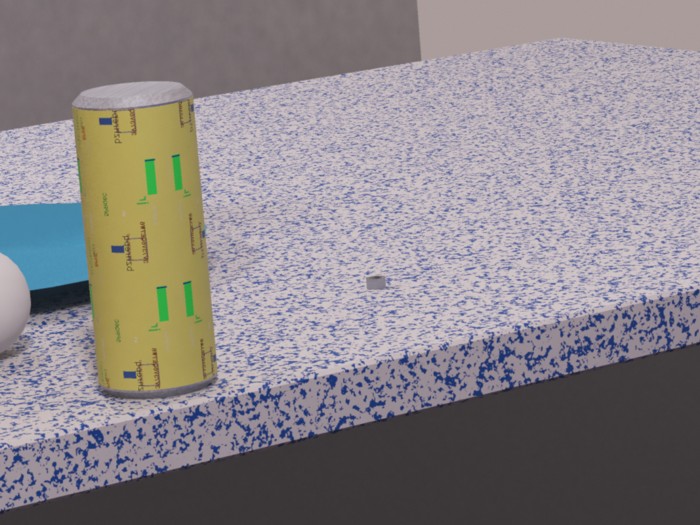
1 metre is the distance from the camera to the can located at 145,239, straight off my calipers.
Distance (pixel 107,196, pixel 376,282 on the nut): 0.19 metres
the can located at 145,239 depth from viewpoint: 1 metre
